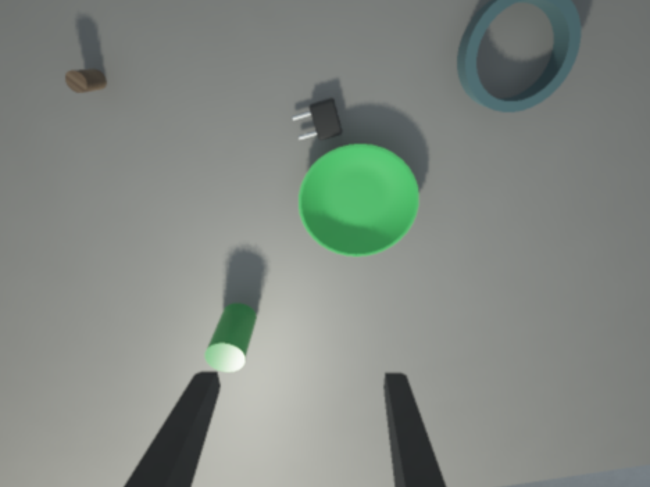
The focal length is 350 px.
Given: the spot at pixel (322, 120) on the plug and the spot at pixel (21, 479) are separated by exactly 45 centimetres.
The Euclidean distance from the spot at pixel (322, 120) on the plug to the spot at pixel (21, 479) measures 45 centimetres.
